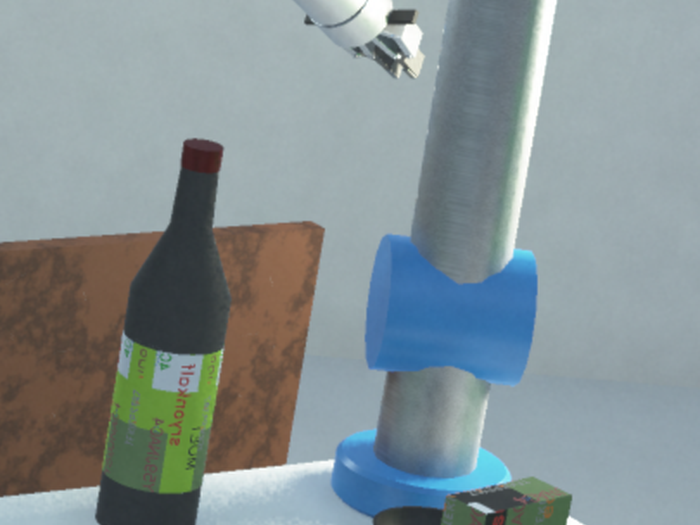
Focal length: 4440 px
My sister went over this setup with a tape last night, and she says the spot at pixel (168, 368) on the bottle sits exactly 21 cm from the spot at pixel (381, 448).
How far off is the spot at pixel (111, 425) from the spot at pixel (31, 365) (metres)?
about 0.26 metres
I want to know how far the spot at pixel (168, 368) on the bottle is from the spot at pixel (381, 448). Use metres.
0.21 metres
